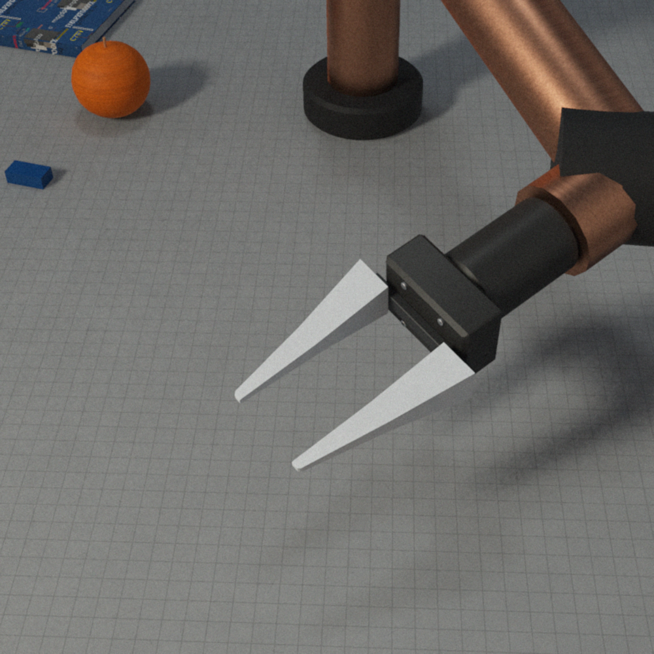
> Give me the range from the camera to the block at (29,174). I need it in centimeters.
99.8 centimetres
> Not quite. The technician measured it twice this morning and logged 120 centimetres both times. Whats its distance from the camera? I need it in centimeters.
120 centimetres
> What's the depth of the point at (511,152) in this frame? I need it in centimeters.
124.2 centimetres
